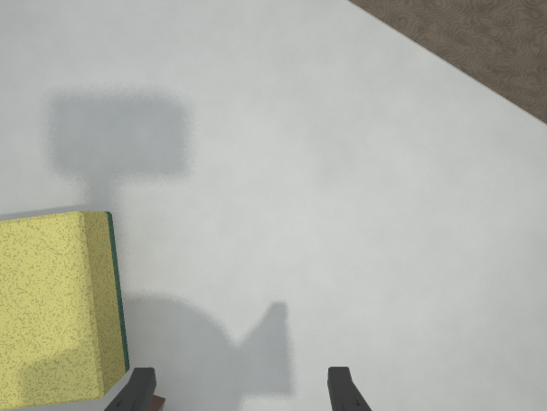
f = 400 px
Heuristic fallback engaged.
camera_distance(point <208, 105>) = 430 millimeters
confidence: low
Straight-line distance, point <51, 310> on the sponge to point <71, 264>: 27 millimeters.
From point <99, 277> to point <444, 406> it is 217 millimeters.
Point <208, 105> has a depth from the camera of 251 millimeters.
